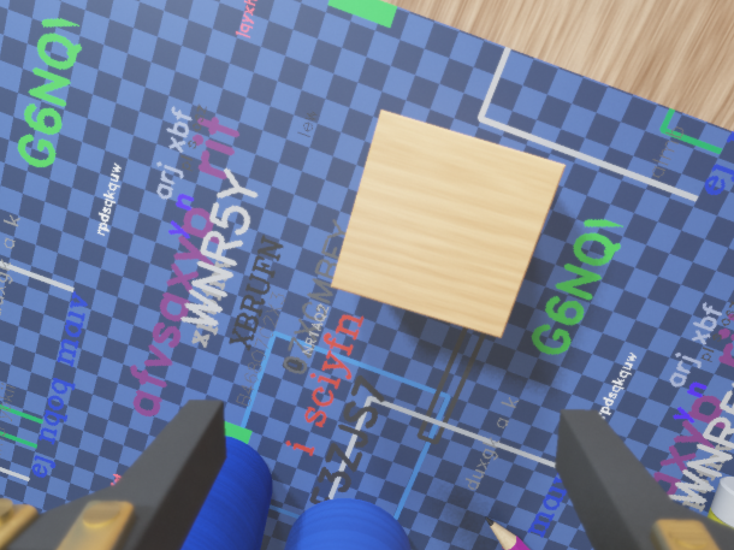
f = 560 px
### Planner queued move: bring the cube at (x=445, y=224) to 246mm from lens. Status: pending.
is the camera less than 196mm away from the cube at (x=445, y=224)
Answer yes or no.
Yes.

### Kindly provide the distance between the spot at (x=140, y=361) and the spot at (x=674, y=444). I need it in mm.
219

